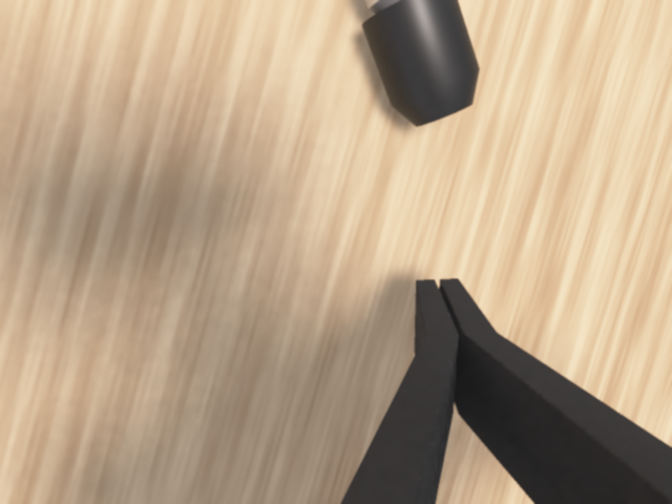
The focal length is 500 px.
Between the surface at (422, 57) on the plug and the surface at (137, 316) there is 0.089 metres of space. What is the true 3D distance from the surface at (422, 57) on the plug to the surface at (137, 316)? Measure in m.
0.089 metres

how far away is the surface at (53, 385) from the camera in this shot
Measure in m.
0.116 metres

